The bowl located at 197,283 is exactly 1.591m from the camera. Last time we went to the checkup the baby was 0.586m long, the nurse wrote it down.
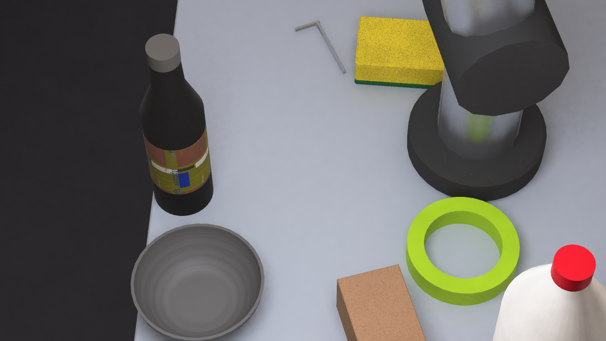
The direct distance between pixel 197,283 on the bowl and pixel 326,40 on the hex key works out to 0.392m.
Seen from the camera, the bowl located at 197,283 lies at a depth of 1.591m.
